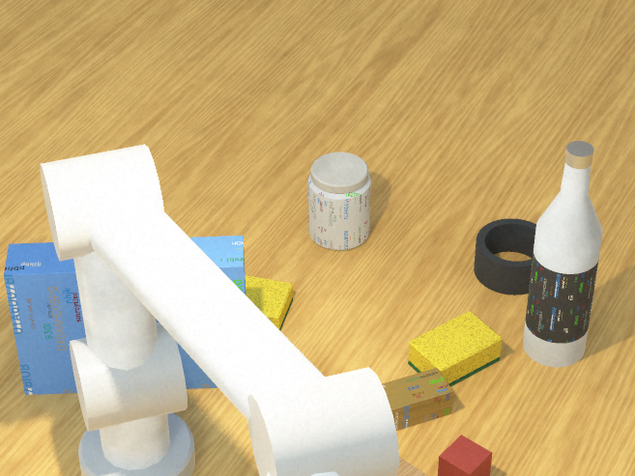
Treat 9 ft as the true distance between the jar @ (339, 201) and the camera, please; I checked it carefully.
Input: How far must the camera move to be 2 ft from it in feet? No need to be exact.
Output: Going by the figure you gave, it's 7 ft.
